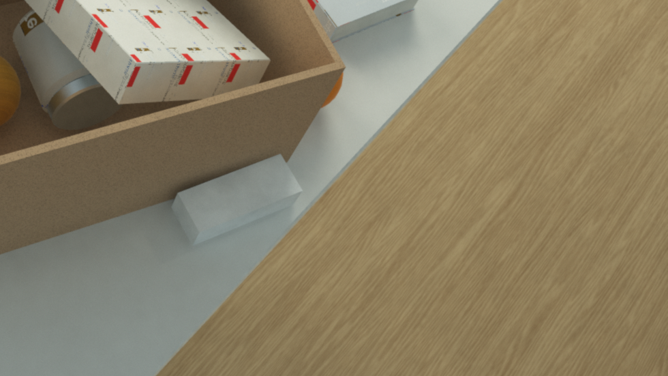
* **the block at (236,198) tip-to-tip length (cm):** 11.8
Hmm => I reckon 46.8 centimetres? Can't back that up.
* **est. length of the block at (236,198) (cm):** 11.8
